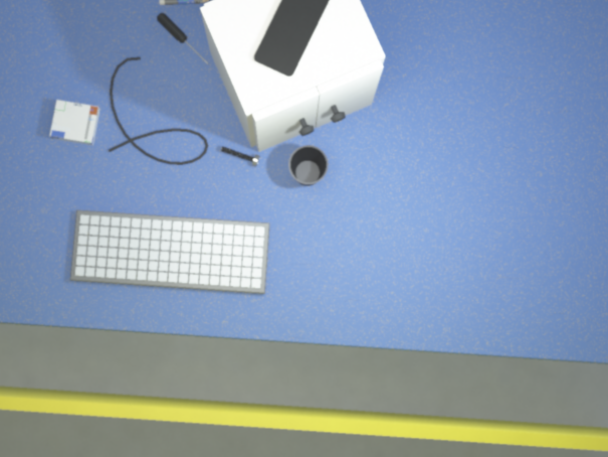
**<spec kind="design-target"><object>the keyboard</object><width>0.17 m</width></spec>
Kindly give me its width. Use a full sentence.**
The keyboard has a width of 0.13 m.

